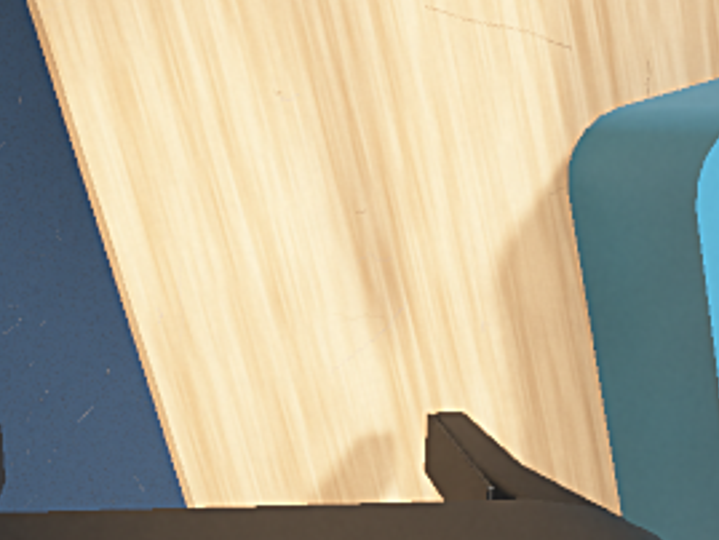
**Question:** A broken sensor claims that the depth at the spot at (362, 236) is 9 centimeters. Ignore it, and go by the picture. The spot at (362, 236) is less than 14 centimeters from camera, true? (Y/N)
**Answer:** N.

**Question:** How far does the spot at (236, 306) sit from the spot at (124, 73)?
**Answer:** 6 centimeters.

